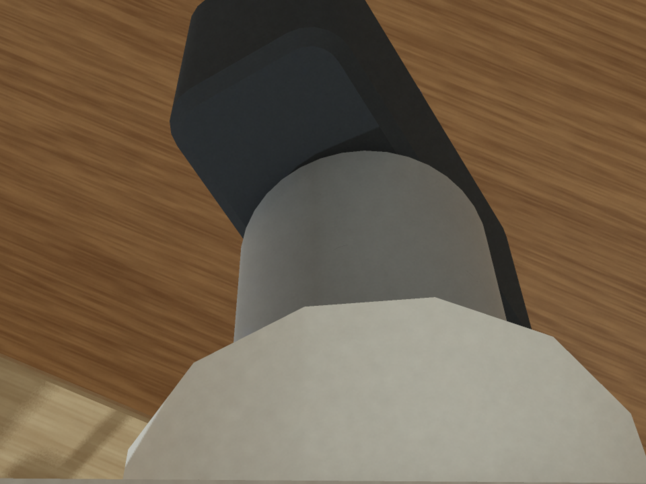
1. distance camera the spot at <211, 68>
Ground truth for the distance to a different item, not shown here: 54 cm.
26 cm.
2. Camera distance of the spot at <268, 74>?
25 cm.
